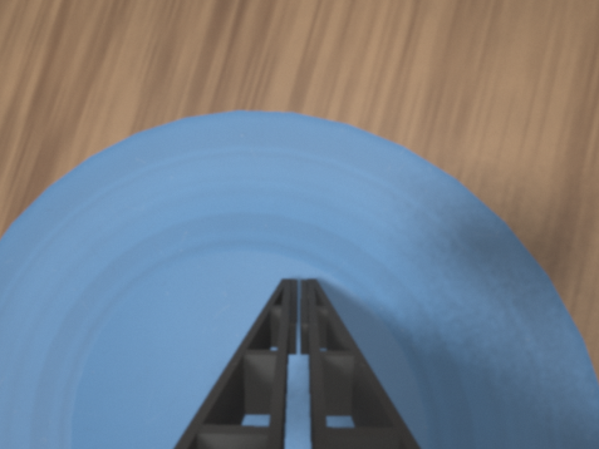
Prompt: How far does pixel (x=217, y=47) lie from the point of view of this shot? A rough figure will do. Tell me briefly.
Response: I'd say 19 centimeters.

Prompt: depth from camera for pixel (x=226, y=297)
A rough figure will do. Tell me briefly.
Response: Roughly 17 centimeters from the viewpoint.

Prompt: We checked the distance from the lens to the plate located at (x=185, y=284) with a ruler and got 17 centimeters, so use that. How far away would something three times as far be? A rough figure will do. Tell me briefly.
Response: It works out to 51 centimeters.

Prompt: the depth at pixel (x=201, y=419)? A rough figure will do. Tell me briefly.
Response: It's 8 centimeters away.

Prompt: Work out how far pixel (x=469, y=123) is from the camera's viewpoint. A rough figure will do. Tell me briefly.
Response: 17 centimeters from the camera.

